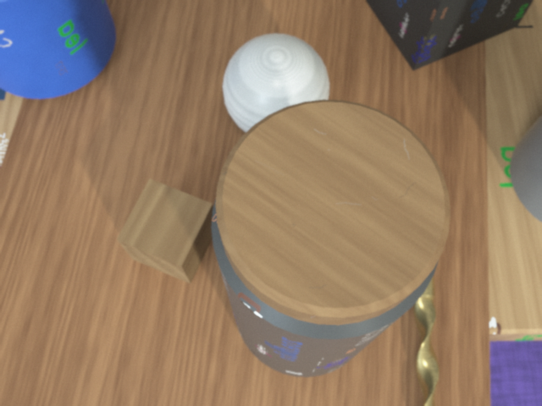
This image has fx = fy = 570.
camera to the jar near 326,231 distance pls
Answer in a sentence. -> The z-distance from the camera to the jar near 326,231 is 15.1 cm.
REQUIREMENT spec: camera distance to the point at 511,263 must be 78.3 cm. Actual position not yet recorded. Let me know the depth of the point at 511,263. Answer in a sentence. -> The depth of the point at 511,263 is 30.2 cm.
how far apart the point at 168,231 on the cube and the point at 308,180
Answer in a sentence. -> The straight-line distance between the point at 168,231 on the cube and the point at 308,180 is 13.1 cm.
